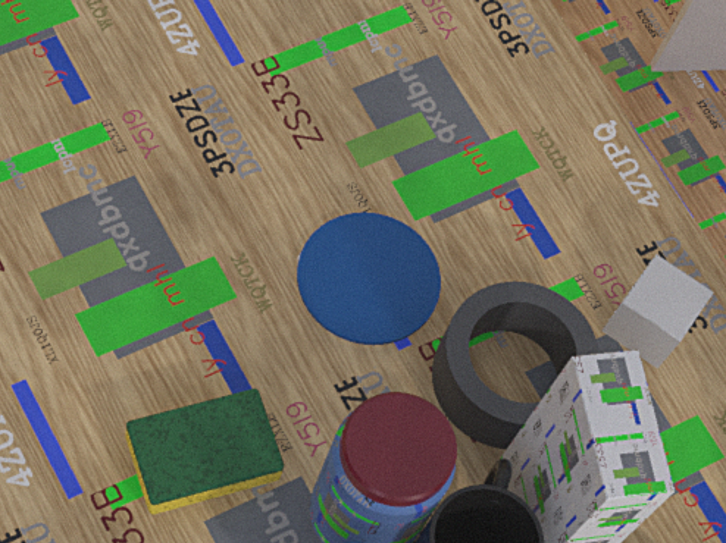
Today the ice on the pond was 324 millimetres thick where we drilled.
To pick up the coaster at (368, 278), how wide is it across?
about 104 millimetres
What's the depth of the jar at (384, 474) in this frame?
about 964 millimetres
